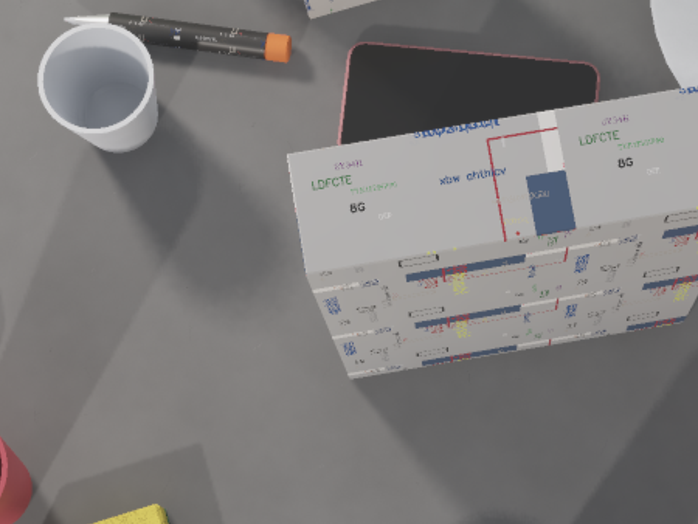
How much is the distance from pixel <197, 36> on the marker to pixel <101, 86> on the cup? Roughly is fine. 0.07 m.
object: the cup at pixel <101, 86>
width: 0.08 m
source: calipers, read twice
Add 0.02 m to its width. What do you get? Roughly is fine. 0.1 m.
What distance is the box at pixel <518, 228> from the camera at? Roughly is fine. 0.94 m.
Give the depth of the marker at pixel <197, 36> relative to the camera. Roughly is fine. 1.27 m.
